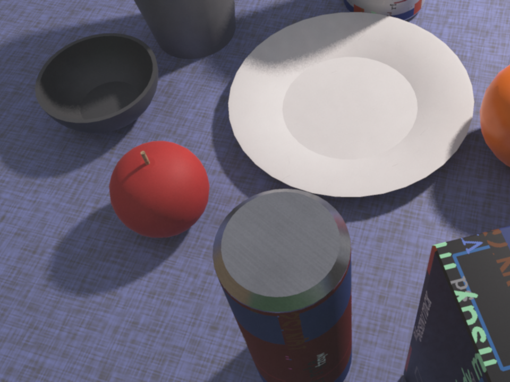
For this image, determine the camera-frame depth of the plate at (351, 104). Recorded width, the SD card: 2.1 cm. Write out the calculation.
Real size ≈ 16.8 cm
Edges: (228, 104), (473, 104)
Apparent size = 473 − 228 = 245 px
Focal length ≈ 620 px
Distance = focal length × real size ÷ apparent size = 620 × 16.8 ÷ 245 = 42.5 cm
